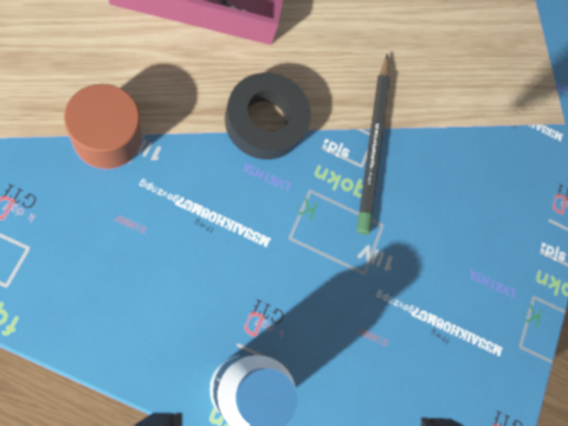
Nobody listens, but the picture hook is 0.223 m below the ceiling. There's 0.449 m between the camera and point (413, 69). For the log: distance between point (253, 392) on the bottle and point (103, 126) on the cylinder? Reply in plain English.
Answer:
It comes to 0.192 m.
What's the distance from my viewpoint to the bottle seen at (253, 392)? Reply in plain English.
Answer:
The depth is 0.272 m.
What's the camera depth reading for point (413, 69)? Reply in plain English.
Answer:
0.449 m from the camera.
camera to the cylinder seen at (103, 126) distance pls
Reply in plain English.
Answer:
The camera is 0.346 m from the cylinder seen at (103, 126).
